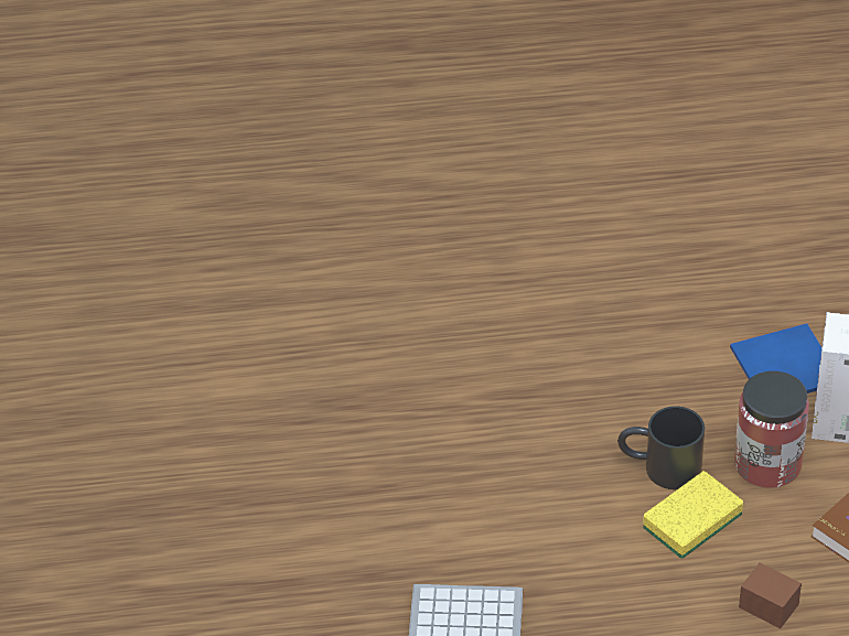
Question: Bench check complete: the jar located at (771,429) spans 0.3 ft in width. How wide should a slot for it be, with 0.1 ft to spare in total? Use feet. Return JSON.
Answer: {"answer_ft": 0.4}

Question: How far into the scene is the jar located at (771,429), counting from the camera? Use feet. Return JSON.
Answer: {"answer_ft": 11.1}

